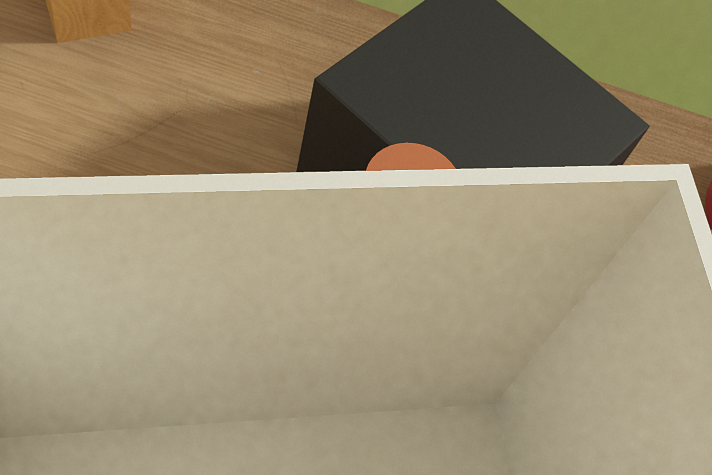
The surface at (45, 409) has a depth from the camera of 34 centimeters.
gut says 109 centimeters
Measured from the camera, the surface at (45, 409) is 34 centimeters away.
